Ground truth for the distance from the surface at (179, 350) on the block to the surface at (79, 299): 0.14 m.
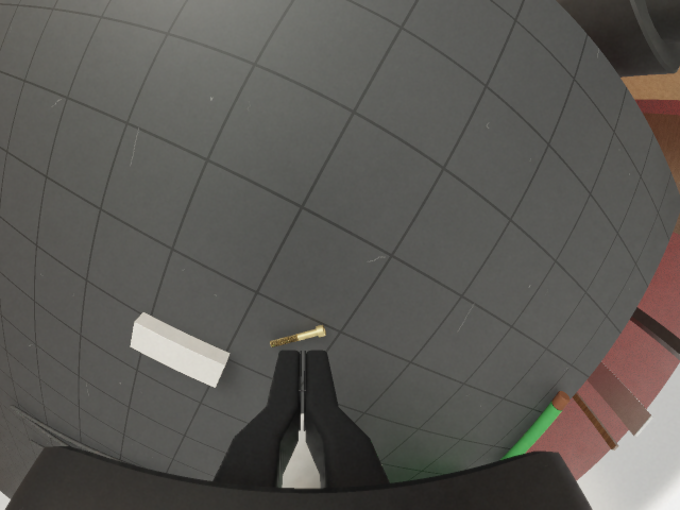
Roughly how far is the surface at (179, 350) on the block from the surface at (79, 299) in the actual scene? 0.14 m.
